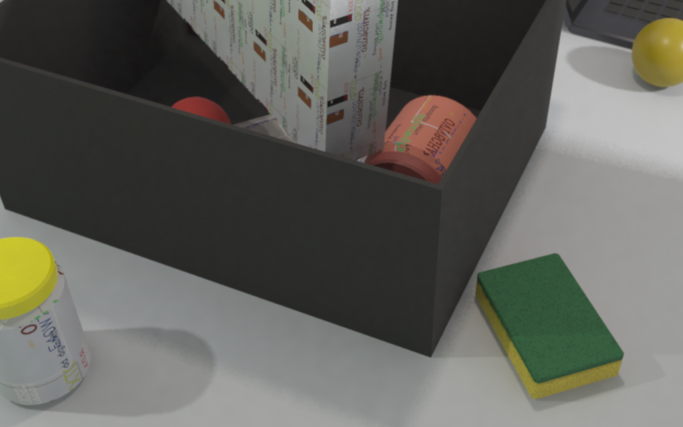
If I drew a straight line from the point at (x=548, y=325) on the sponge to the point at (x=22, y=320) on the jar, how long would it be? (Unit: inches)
14.5 inches
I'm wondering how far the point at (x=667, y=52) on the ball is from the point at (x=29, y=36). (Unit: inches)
22.8 inches
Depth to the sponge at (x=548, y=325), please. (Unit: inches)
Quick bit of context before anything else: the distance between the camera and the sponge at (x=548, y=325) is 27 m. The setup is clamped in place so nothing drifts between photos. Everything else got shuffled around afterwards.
That 27 m doesn't fit this picture. I'd estimate 27.3 inches.
